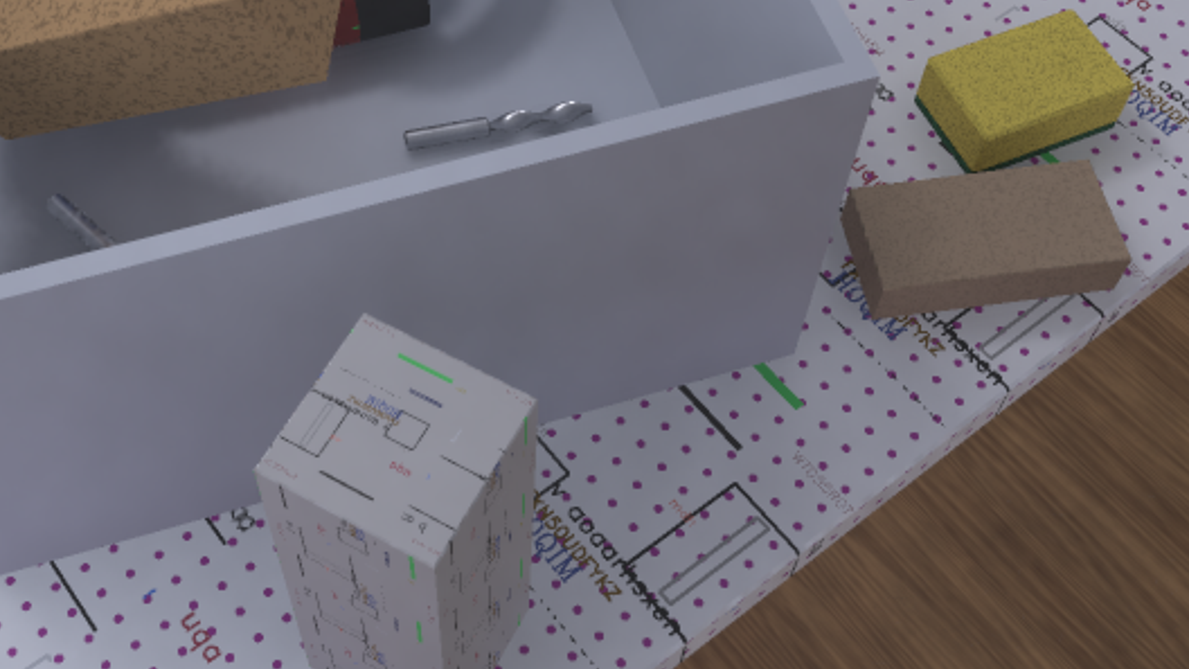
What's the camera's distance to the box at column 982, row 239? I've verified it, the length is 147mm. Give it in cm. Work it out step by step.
Actual size = 14.7 cm (as stated)
Edges: (852, 255), (1115, 222)
Apparent size = sqrt((1115 - 852)^2 + (255 - 222)^2) = 265 px
Focal length ≈ 1640 px
Depth = focal length * actual size / apparent size = 1640 * 14.7 / 265 = 91.0 cm
